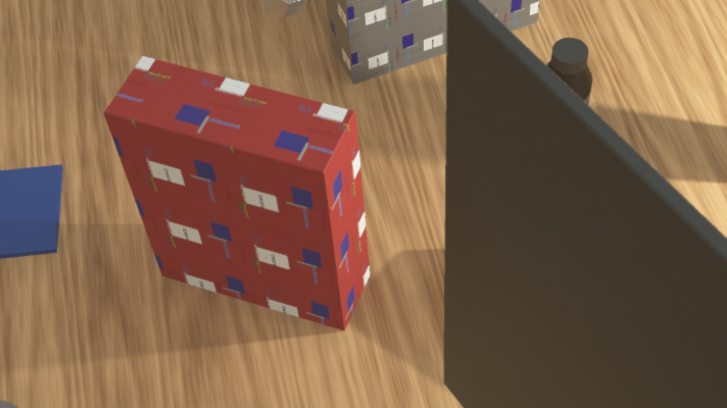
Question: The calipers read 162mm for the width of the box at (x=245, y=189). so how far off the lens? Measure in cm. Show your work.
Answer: True size ≈ 16.2 cm (given)
Edge pixels: (121, 161), (365, 225)
Apparent size = √((365 - 121)² + (225 - 161)²) = 252 px
Focal length ≈ 1140 px
Depth = focal length · true size / apparent size = 1140 · 16.2 / 252 = 73.3 cm
